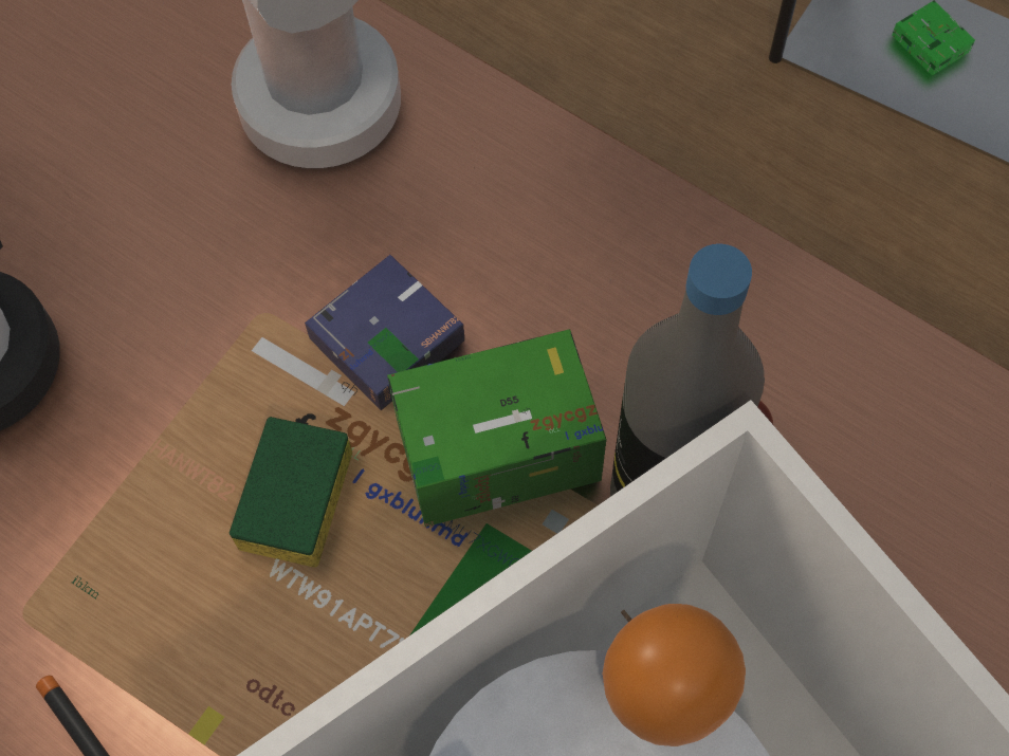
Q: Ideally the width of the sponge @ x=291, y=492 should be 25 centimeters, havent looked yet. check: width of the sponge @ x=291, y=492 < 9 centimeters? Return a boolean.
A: True
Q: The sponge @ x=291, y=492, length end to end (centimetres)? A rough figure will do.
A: Approx. 9 centimeters
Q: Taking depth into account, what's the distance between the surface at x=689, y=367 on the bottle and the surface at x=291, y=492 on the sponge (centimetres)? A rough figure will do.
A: Approx. 31 centimeters
